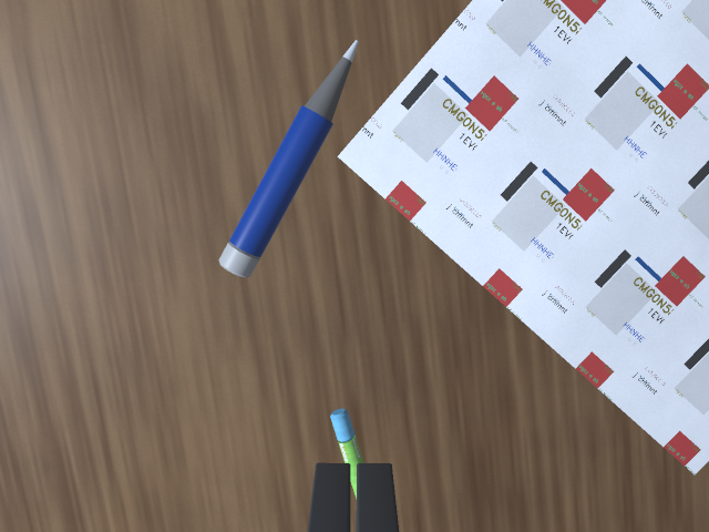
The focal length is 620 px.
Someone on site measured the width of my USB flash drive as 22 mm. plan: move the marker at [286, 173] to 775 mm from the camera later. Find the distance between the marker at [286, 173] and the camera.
235 mm
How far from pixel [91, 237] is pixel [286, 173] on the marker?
85 mm
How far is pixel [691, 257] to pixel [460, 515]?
149 mm
